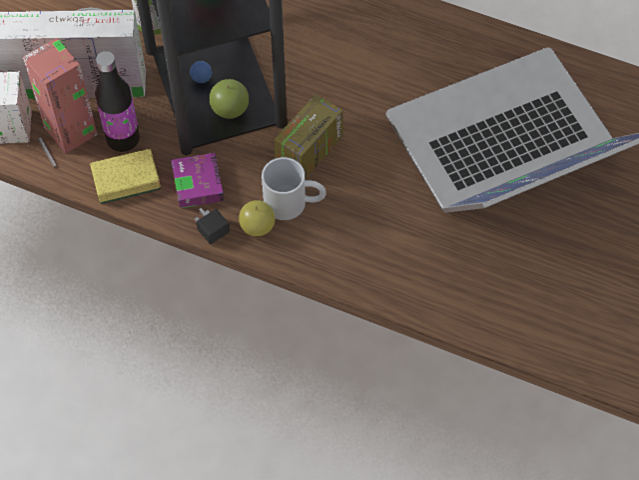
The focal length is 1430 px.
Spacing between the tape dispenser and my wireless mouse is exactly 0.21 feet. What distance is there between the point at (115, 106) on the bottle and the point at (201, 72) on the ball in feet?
0.7
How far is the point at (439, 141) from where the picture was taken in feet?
8.3
